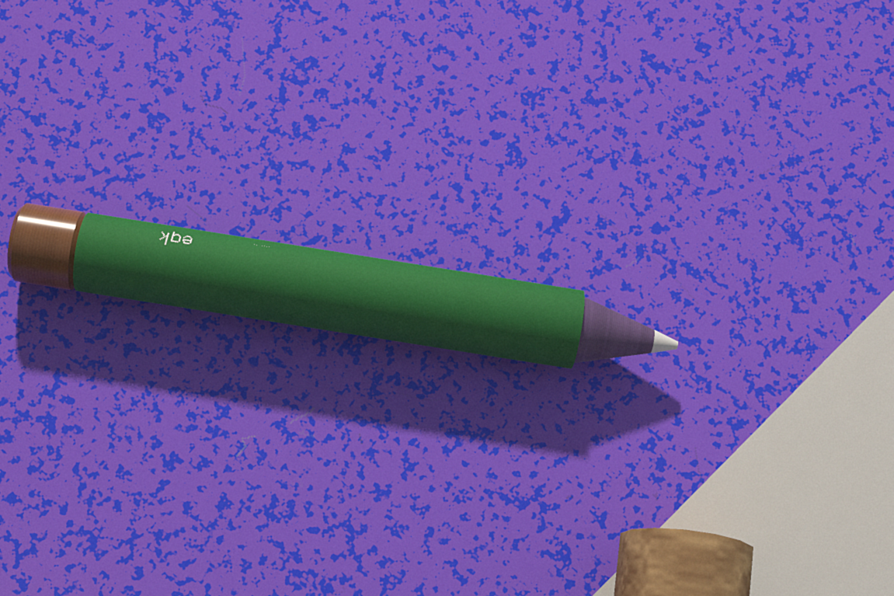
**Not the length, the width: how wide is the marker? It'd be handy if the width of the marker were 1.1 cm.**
1.5 cm

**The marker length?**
13.1 cm

